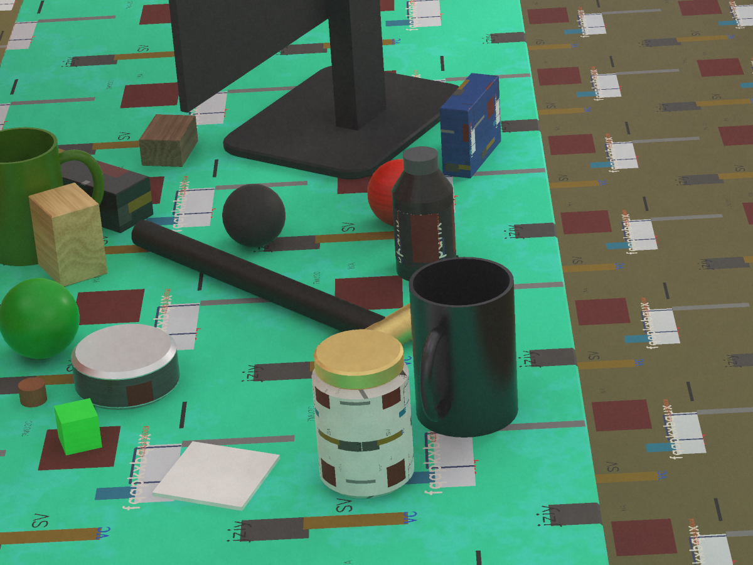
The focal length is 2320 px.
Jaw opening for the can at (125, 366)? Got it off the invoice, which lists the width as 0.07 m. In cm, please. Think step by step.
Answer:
True size ~ 7.0 cm (from the question)
Answer: 7.0 cm
